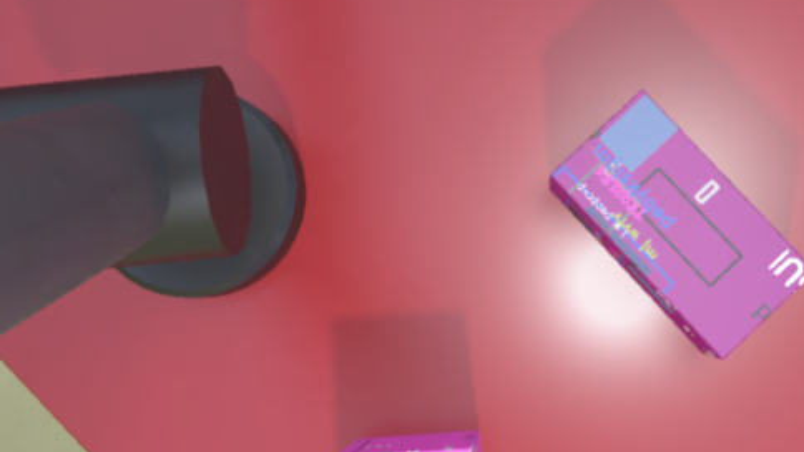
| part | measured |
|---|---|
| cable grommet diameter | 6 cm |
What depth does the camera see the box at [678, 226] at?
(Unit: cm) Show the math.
Physical size ~ 12.3 cm
Edge pixels: (592, 137), (765, 318)
Size in the image = sqrt((765 - 592)**2 + (318 - 137)**2) = 250 px
Focal length ~ 1180 px
Distance from the camera = focal length * physical size / size in the image = 1180 * 12.3 / 250 = 58.1 cm
